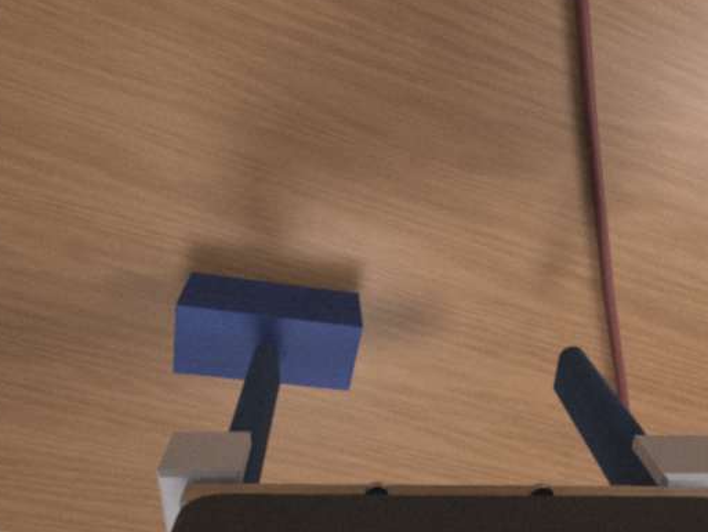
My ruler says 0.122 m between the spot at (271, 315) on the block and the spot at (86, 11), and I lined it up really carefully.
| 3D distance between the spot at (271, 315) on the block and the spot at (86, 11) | 0.122 m |
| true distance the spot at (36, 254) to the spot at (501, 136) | 0.191 m |
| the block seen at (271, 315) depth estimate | 0.195 m |
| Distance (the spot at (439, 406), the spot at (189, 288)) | 0.134 m |
